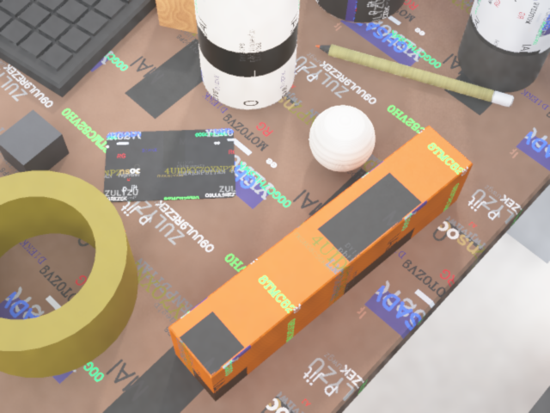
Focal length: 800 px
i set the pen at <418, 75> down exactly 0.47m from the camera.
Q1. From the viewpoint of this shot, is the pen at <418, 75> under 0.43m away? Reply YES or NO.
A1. NO

